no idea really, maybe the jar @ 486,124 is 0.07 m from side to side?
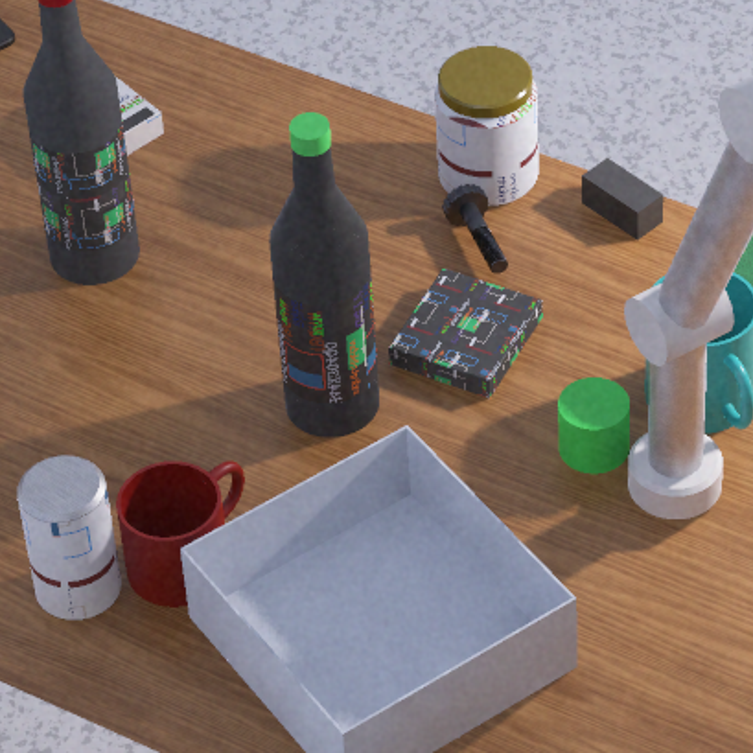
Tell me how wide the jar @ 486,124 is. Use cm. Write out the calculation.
Depth ≈ 281.6 cm
Endpoints: (437, 127), (537, 124)
Span in pixels = √((537 - 437)² + (127 - 124)²) = 100 px
Focal length ≈ 3380 px
Actual span = depth · span in pixels / focal length = 281.6 · 100 / 3380 = 8.3 cm
